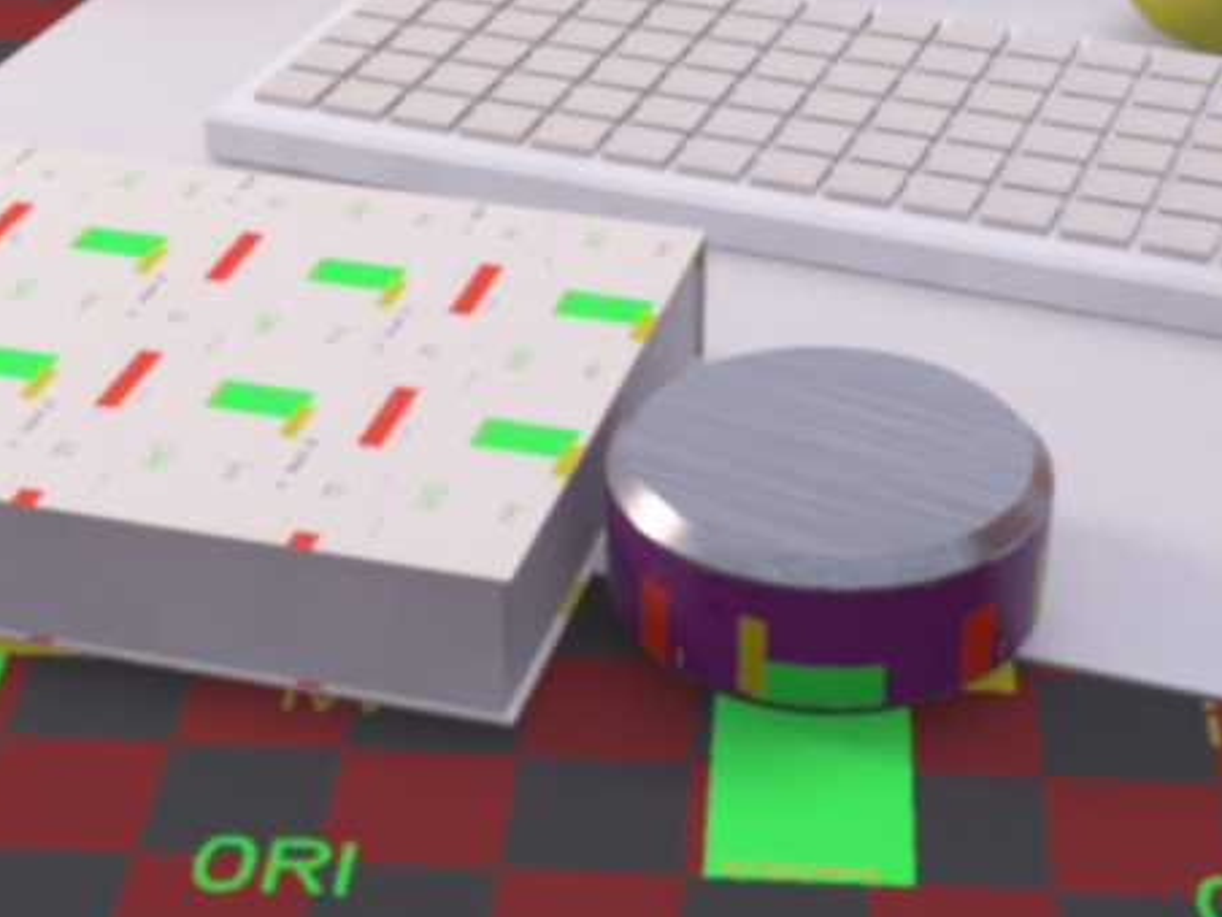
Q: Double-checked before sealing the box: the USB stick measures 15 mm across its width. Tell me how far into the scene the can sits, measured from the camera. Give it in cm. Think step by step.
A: Actual size ≈ 8.2 cm
Edges: (606, 531), (1050, 531)
Apparent size = 1050 − 606 = 444 px
Focal length ≈ 2860 px
Distance from the camera = focal length × actual size ÷ apparent size = 2860 × 8.2 ÷ 444 = 52.8 cm
